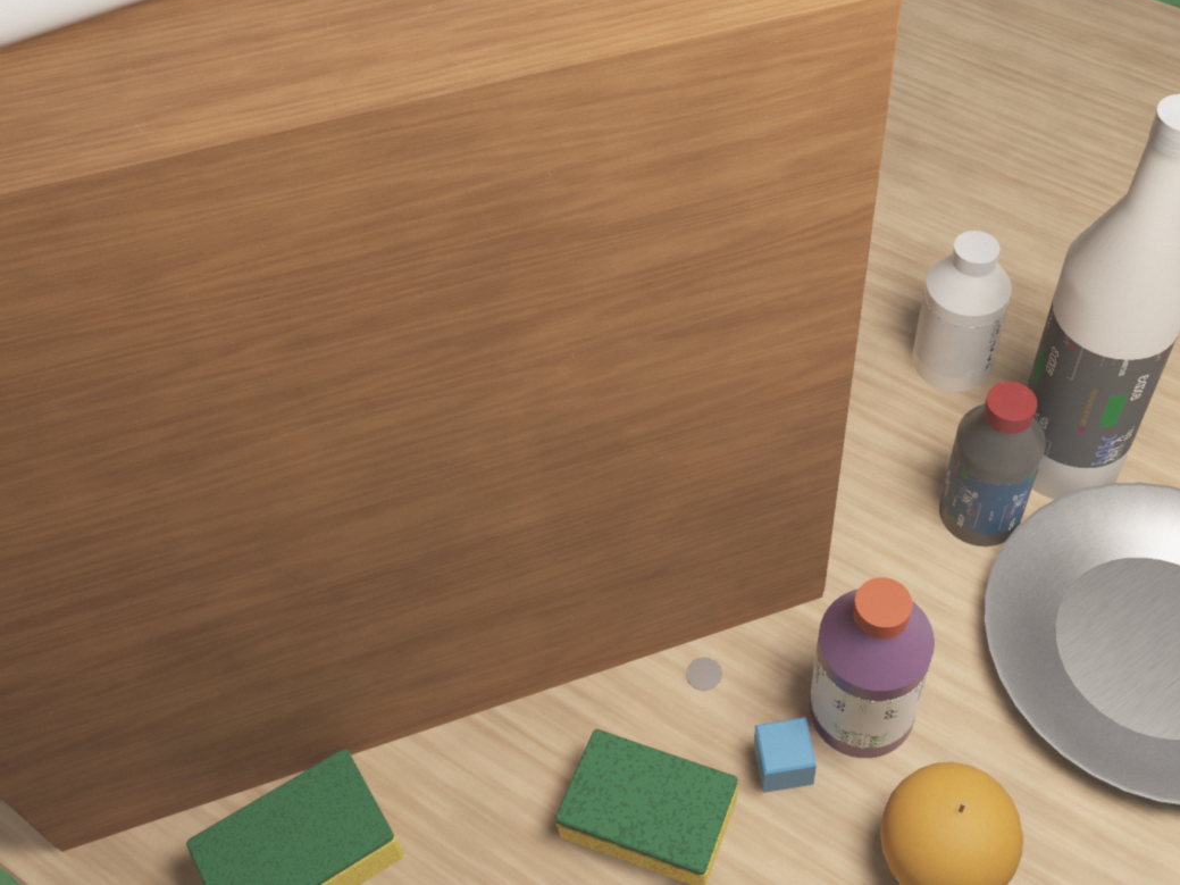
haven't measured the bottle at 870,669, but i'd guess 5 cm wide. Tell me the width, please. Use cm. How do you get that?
Depth ≈ 71.8 cm
Endpoints: (816, 656), (926, 678)
Span in the image = √((926 − 816)² + (678 − 656)²) = 112 px
Focal length ≈ 1330 px
Actual span = depth × span in the image / focal length = 71.8 × 112 / 1330 = 6.0 cm
